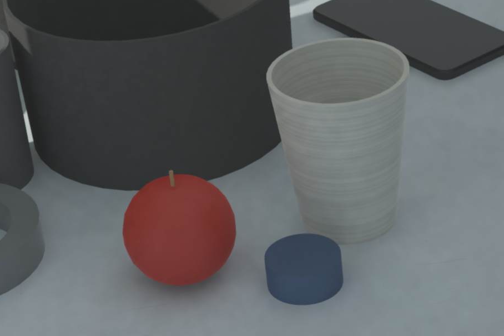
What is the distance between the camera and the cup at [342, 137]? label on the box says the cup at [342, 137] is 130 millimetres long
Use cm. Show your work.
True span ≈ 13.0 cm (your figure)
Edges: (324, 235), (340, 38)
Apparent span = √((340 − 324)² + (235 − 38)²) = 198 px
Focal length ≈ 1580 px
Depth = focal length × true span / apparent span = 1580 × 13.0 / 198 = 103.7 cm
